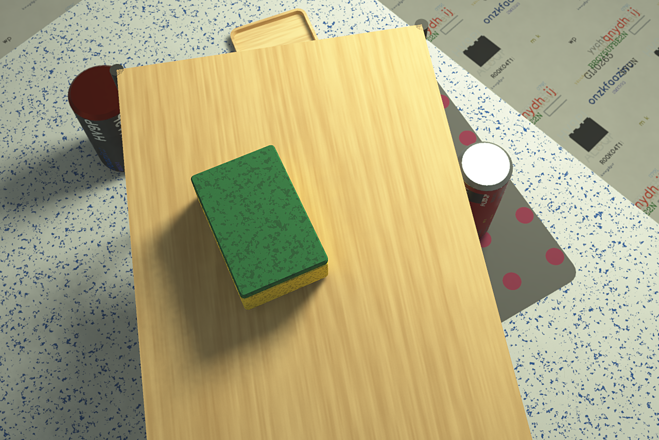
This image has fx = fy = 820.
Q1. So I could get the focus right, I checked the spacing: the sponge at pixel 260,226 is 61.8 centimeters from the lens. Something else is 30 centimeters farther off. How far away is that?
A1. 91.8 centimeters

